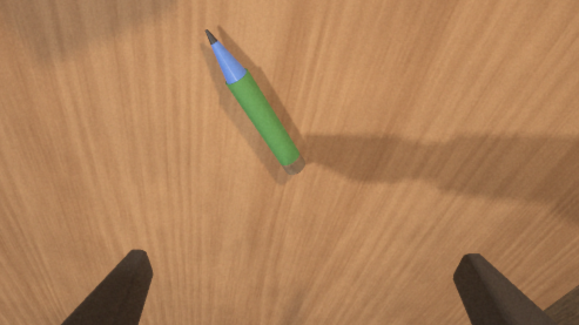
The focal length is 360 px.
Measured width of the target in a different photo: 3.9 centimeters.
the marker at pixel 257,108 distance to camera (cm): 17
